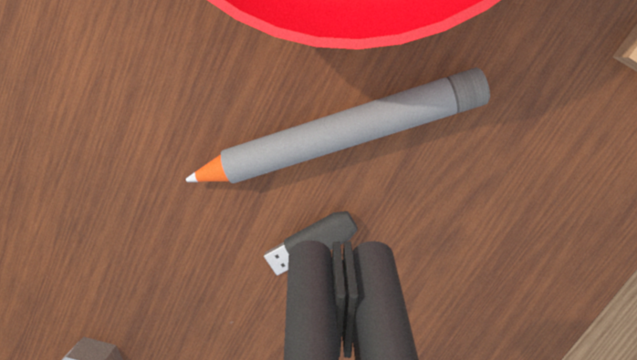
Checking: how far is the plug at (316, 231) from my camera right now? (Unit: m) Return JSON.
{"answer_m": 0.206}

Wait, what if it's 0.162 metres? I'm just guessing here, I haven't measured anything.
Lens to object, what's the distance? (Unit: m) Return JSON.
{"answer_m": 0.206}

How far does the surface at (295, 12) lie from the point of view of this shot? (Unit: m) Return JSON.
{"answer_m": 0.157}

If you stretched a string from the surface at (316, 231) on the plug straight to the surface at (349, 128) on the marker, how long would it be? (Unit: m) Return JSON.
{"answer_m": 0.052}

